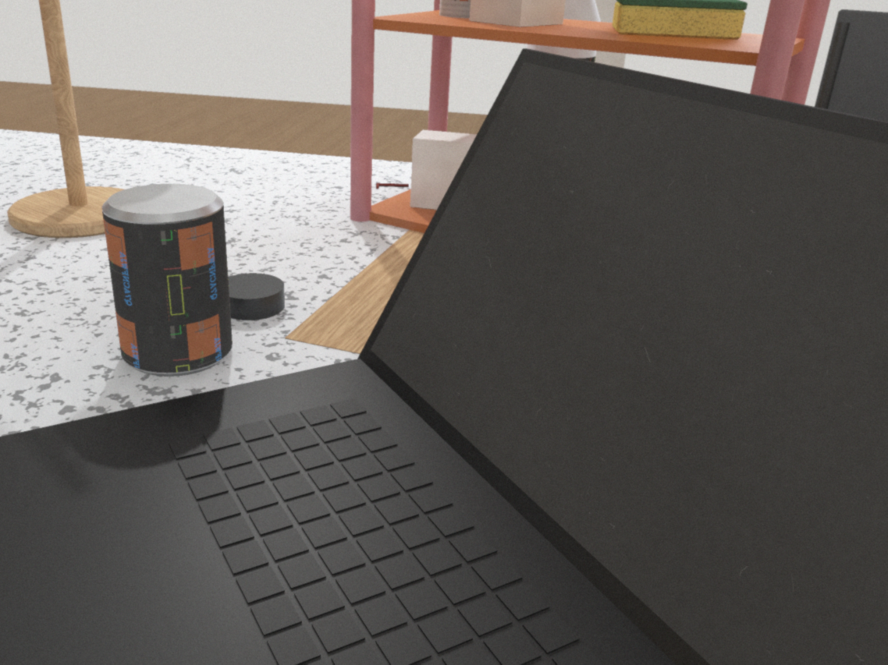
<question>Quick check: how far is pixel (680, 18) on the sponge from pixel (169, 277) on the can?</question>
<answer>Straight line: 46 cm.</answer>
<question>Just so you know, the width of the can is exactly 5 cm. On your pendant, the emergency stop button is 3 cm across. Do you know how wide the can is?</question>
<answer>5 cm wide.</answer>
